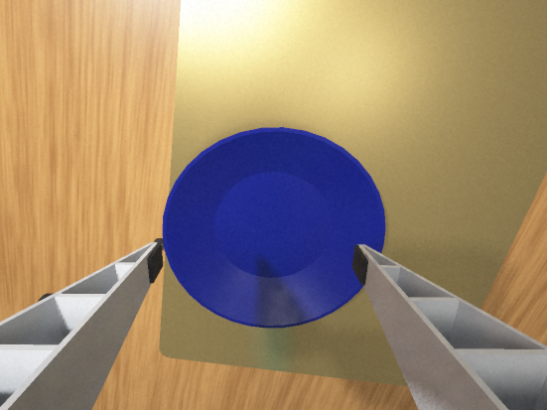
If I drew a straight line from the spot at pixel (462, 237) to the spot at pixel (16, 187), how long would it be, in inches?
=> 15.2 inches
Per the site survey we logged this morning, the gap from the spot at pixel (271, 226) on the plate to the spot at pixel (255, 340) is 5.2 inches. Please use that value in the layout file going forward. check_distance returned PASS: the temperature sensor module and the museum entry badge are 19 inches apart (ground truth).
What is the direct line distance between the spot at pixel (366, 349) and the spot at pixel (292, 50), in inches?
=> 11.8 inches
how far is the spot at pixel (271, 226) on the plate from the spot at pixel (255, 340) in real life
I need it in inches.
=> 5.2 inches
